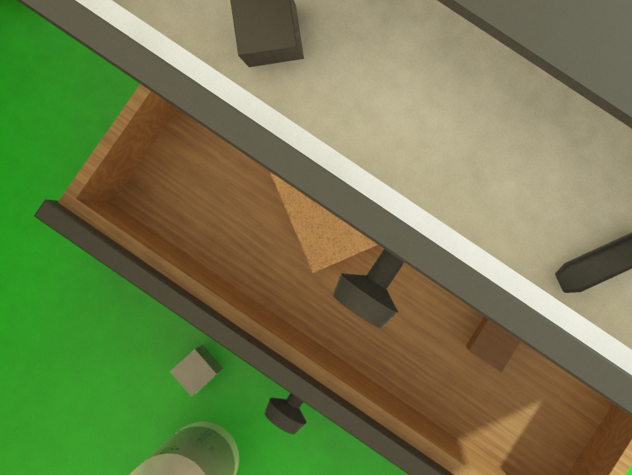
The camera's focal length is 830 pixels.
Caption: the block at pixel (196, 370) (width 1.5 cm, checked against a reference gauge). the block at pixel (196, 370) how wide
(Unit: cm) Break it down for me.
Physical size = 1.5 cm (from the question)
There's nothing to calculate: the width is 1.5 cm.
